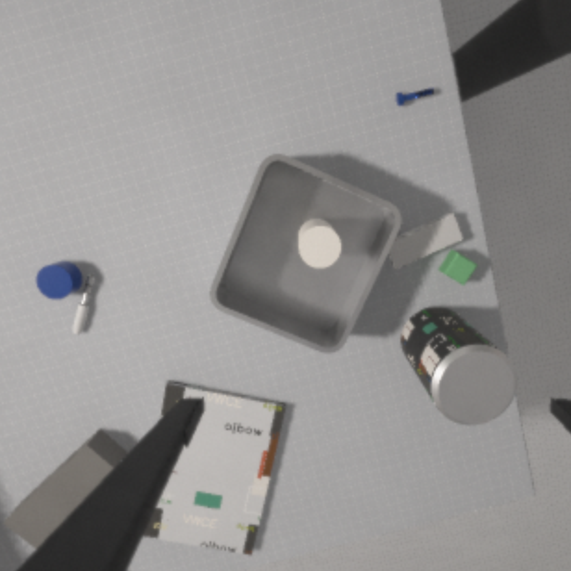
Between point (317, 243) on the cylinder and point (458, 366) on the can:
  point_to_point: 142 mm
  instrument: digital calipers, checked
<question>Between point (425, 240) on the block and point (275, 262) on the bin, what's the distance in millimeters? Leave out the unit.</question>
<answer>140</answer>
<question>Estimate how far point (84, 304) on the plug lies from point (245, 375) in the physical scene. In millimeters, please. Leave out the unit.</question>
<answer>167</answer>
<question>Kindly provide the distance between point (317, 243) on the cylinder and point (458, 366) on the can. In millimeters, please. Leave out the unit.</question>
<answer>142</answer>
